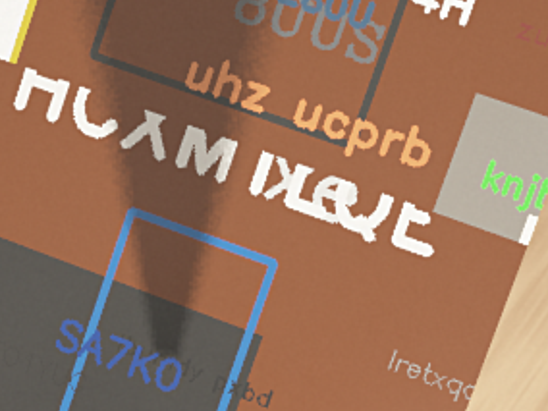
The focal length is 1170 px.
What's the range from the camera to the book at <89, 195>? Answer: 0.204 meters
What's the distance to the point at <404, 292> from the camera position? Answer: 0.198 meters
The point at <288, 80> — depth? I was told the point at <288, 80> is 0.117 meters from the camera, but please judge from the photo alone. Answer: 0.199 meters
